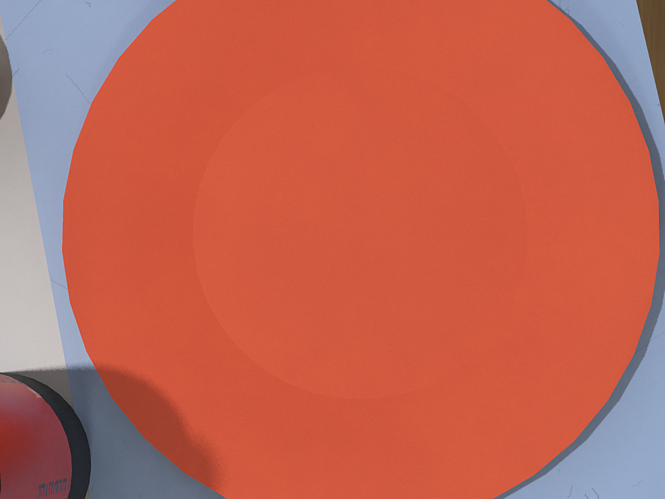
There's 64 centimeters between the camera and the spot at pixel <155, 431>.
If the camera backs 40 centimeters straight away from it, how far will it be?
104 centimeters

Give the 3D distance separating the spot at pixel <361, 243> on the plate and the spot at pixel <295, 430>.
8.7 centimeters

